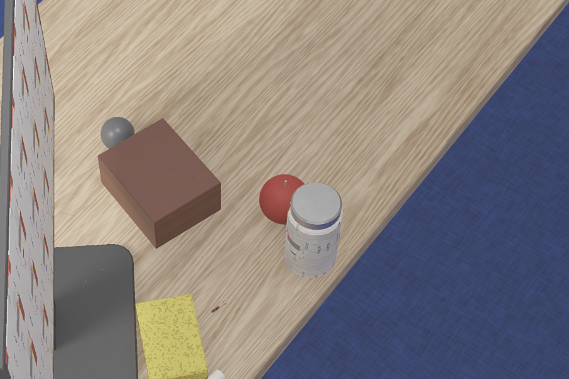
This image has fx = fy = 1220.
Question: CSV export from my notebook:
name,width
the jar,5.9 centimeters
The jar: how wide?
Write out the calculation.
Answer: Real span: about 5.9 cm (your figure)
So the width is 5.9 cm.
